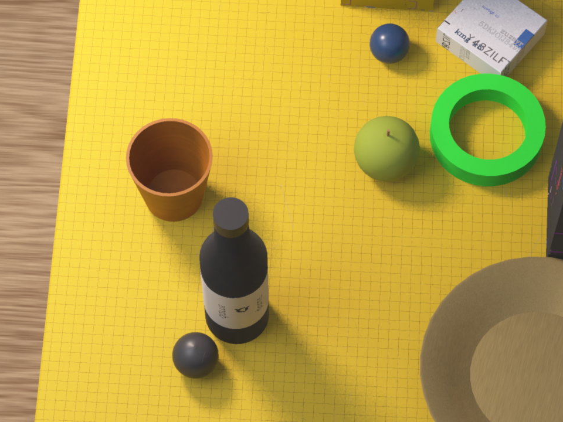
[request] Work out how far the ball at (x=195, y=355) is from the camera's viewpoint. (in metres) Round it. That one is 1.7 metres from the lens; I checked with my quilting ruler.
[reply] 1.7
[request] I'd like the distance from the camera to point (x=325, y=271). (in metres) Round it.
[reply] 1.8
